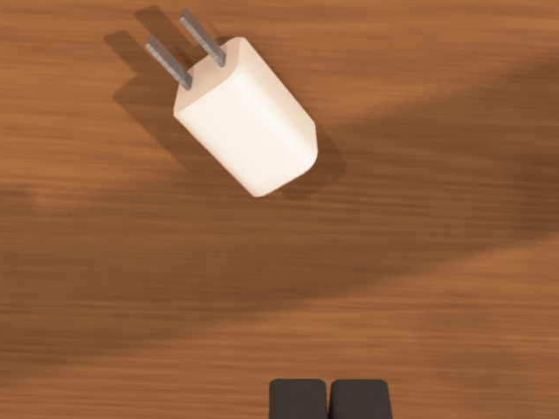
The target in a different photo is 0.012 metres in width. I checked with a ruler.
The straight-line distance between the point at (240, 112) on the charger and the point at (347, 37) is 0.043 metres.
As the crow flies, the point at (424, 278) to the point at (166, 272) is 0.106 metres.
